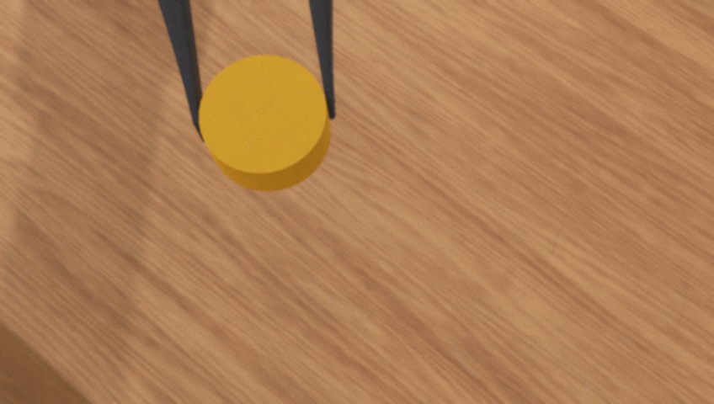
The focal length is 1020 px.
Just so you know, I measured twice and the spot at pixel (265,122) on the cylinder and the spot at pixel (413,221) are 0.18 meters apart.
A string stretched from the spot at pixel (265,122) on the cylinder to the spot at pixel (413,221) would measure 0.18 meters.
